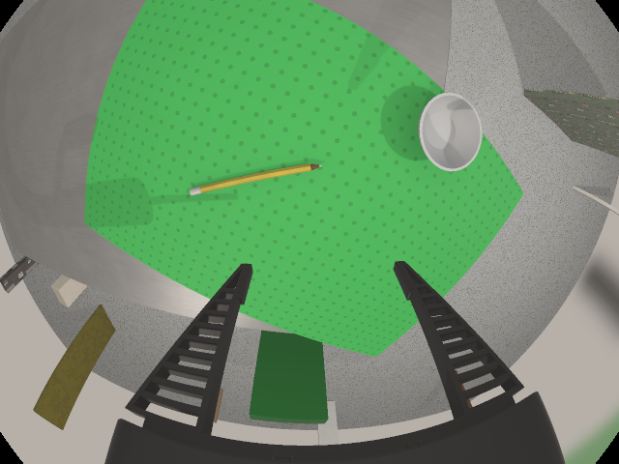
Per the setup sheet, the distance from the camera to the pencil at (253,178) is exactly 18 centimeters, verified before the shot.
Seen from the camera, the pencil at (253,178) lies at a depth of 18 centimeters.
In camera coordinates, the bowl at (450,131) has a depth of 16.4 centimeters.
